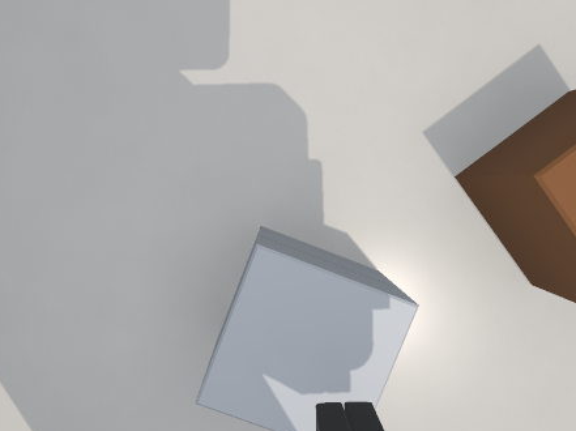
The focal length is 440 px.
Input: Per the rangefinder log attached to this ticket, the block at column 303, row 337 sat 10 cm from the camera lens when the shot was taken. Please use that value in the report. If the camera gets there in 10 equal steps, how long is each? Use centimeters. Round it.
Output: 1
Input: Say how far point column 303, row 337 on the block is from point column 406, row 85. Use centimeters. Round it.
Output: 8
